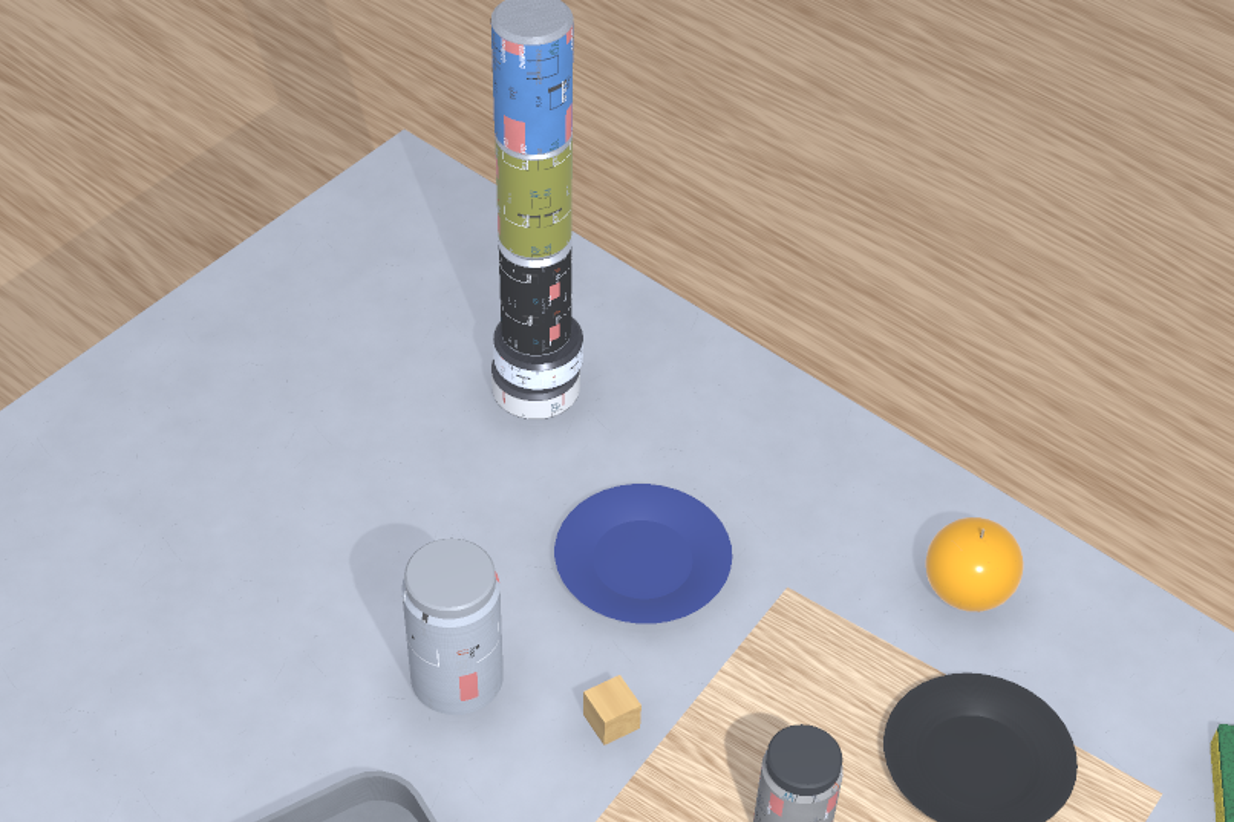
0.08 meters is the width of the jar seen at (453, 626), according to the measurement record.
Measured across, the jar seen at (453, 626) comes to 0.08 meters.
